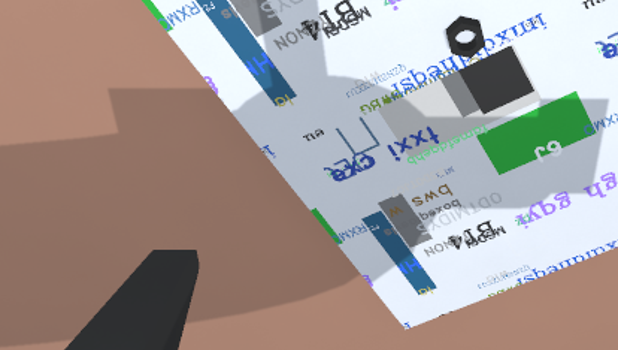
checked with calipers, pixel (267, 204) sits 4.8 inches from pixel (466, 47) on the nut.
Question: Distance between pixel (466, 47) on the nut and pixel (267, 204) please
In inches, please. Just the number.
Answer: 4.8

